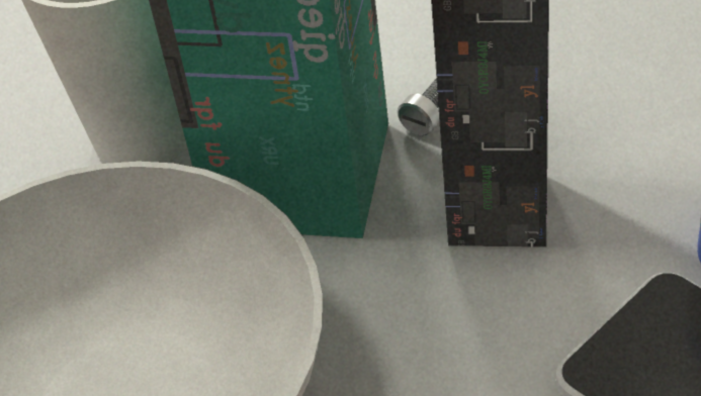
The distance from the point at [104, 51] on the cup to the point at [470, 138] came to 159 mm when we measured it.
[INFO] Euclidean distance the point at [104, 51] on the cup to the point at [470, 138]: 159 mm
